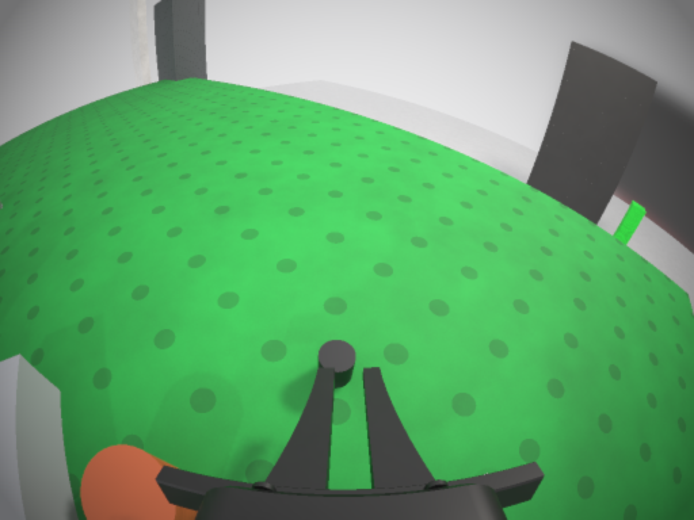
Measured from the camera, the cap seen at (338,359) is 12.8 centimetres away.
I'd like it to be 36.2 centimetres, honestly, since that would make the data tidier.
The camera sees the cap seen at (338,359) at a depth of 12.8 centimetres.
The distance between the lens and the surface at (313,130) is 39.5 centimetres.
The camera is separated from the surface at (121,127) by 42.3 centimetres.
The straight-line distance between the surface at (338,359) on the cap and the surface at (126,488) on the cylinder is 10.1 centimetres.
